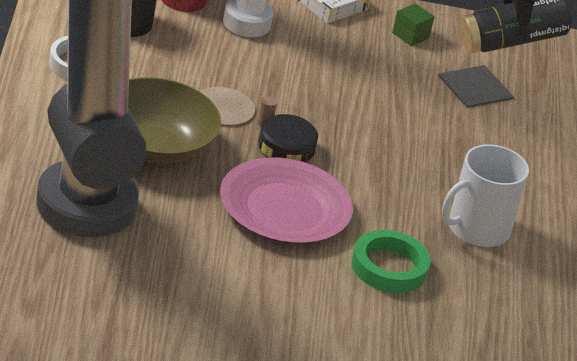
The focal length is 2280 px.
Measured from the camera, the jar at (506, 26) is 3.2 meters away.
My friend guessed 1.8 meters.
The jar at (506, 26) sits 3.2 meters from the camera.
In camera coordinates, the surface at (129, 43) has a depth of 3 meters.
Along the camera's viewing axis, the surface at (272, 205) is 3.2 meters out.
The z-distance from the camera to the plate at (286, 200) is 3.3 meters.
